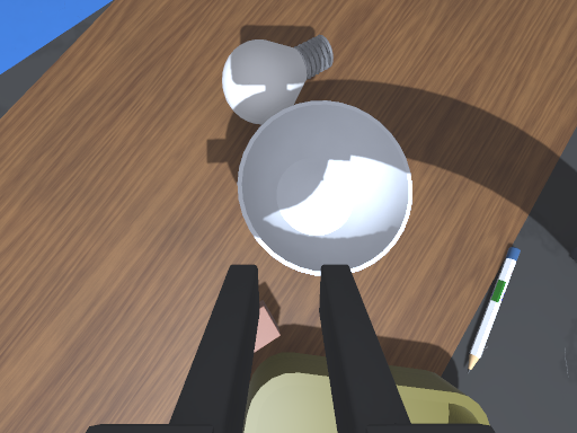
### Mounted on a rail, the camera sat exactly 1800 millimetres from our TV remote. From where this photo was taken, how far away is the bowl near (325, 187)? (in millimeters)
~239 mm.

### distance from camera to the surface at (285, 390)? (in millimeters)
~219 mm.

